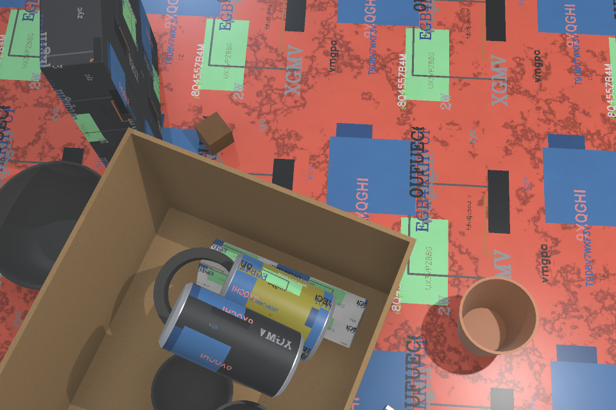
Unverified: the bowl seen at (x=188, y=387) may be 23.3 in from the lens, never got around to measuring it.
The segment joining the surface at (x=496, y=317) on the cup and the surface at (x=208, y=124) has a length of 16.4 in.
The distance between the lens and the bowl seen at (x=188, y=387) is 35.8 in.
